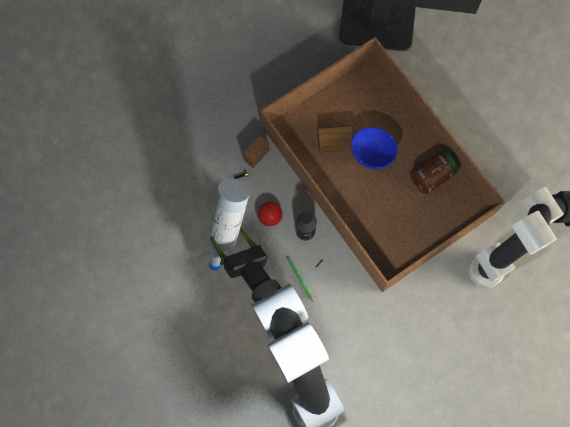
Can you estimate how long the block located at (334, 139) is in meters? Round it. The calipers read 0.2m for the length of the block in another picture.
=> I'd say 0.1m.
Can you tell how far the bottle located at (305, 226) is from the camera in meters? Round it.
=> 2.4m or so.
